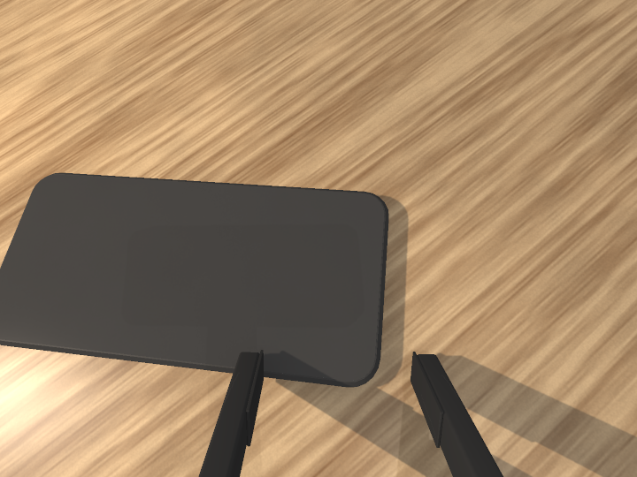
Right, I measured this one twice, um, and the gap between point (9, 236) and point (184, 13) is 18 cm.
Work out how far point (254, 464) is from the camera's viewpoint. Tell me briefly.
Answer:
Point (254, 464) is at a depth of 17.3 cm.
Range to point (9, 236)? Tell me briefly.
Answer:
Relative to the camera, point (9, 236) sits at a depth of 22.5 cm.
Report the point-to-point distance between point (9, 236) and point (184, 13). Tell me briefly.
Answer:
A straight line from point (9, 236) to point (184, 13) would be 18 cm long.
